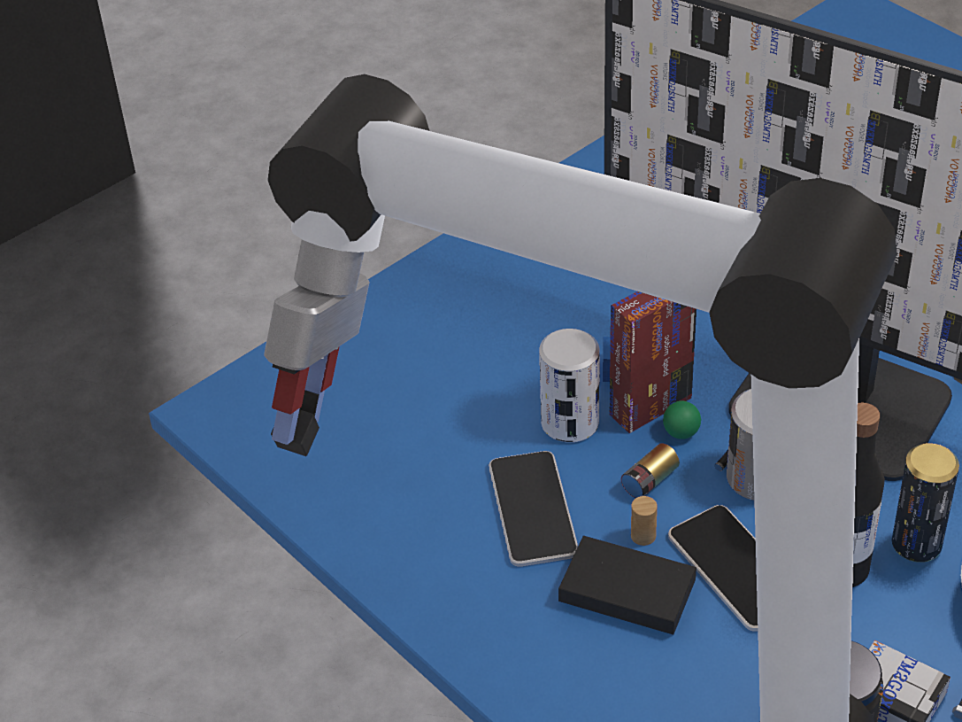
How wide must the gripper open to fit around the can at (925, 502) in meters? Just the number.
0.05
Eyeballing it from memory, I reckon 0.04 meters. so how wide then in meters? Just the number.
0.05
